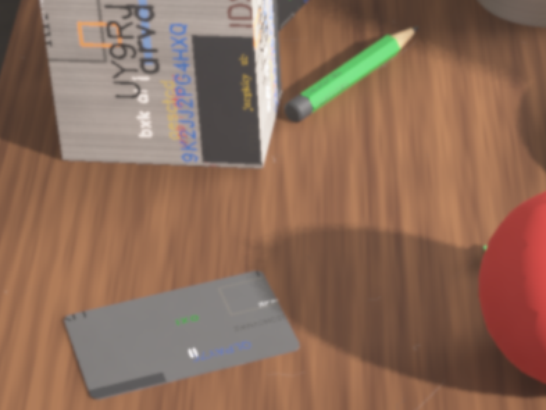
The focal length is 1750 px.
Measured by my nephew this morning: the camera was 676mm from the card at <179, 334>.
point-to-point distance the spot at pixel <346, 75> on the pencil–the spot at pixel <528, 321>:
230mm
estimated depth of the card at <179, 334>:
676mm
